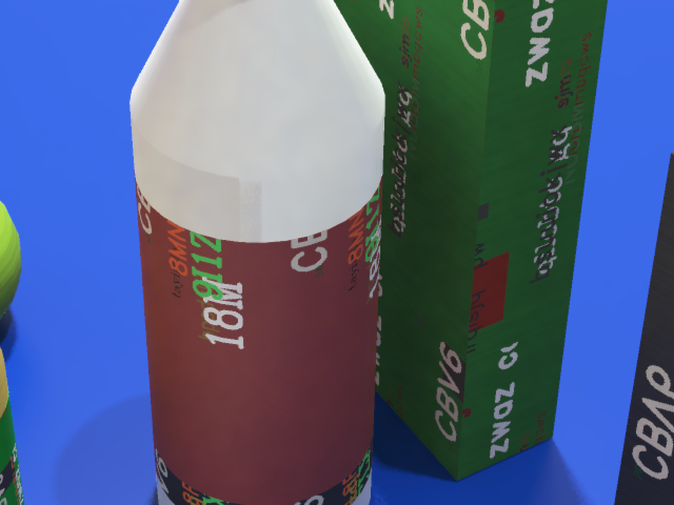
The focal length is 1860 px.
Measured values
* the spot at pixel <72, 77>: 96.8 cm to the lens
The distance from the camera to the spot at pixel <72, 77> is 96.8 cm.
